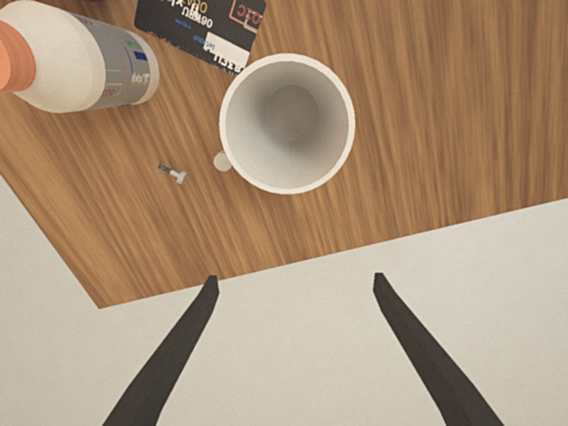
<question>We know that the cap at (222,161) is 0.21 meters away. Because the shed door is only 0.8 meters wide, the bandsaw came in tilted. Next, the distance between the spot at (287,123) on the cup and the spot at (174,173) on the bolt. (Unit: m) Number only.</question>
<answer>0.097</answer>
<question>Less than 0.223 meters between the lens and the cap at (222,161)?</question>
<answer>yes</answer>
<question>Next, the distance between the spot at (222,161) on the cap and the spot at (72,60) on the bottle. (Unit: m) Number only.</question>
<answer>0.1</answer>
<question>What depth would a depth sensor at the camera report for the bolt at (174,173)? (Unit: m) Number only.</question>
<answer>0.226</answer>
